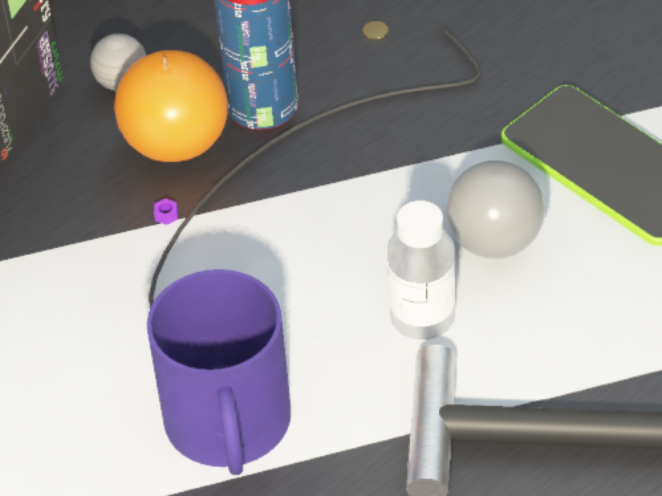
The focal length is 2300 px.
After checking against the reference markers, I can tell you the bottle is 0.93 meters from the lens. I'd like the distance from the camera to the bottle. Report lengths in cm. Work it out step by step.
Distance from the camera ≈ 93.0 cm (given)
Answer: 93.0 cm
